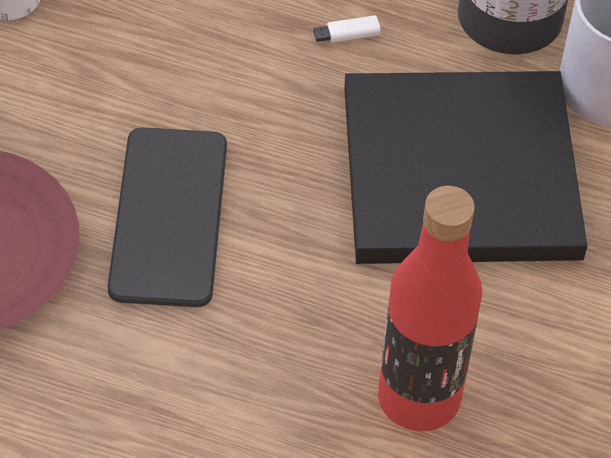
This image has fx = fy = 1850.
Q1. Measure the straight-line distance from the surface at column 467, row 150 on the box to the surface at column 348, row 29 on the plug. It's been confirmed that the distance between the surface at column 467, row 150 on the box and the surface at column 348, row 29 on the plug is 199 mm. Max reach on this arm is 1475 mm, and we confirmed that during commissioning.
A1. From what you told me, 199 mm.

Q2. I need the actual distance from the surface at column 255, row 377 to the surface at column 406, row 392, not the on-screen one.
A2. 152 mm

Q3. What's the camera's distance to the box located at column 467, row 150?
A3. That's 1796 mm.

